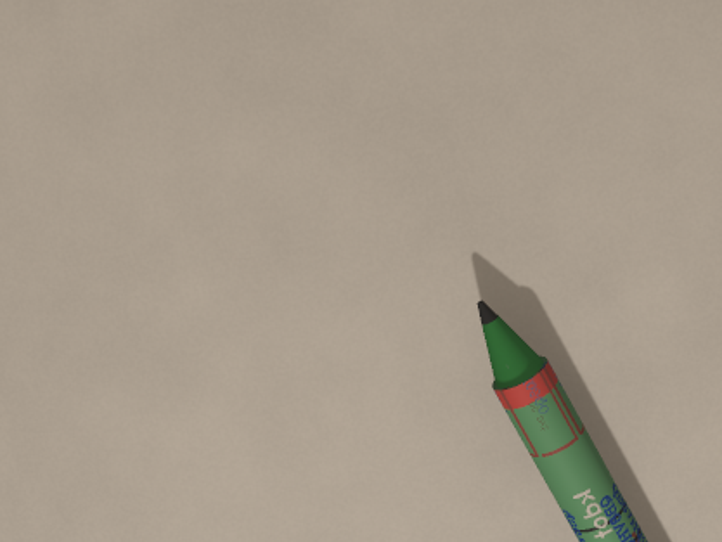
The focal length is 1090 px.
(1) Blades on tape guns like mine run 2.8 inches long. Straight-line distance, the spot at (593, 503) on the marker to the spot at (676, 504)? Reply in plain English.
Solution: Around 0.9 inches, point to point.
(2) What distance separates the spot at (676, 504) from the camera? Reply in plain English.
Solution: 8.9 inches or so.
